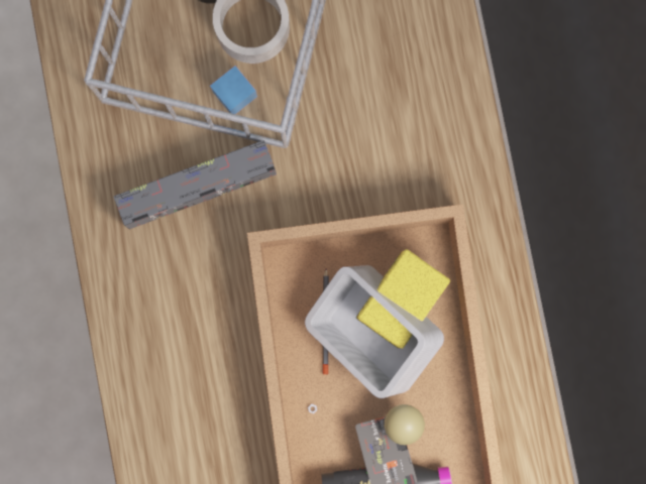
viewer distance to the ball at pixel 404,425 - 1.66 metres
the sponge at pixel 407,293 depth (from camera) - 1.68 metres
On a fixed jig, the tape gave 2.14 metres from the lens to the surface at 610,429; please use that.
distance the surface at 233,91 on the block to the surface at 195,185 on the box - 0.13 metres
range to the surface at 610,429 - 2.14 metres
